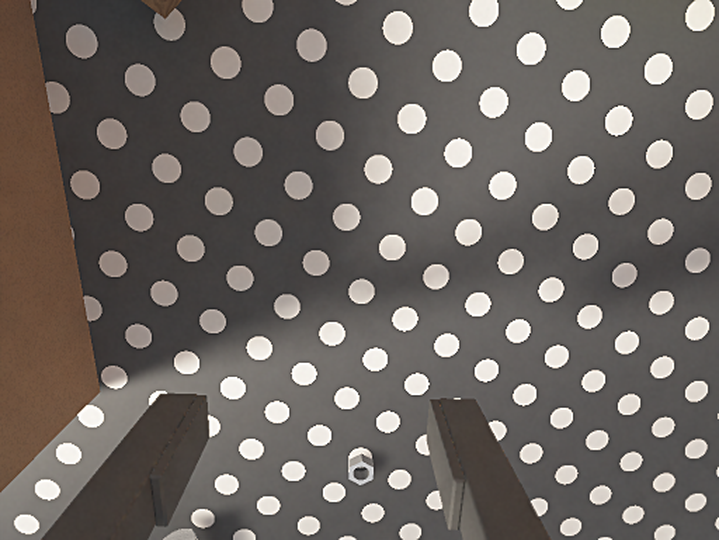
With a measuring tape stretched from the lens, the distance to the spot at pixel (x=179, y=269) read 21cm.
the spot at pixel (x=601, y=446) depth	24.7cm.
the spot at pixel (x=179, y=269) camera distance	21cm.
